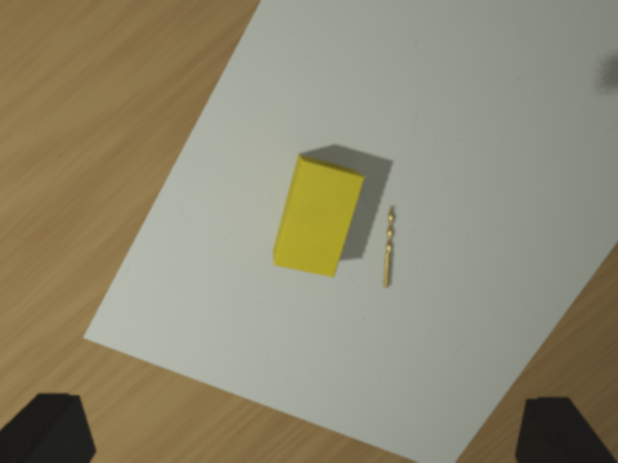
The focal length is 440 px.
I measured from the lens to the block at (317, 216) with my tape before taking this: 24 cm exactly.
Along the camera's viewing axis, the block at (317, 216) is 24 cm out.
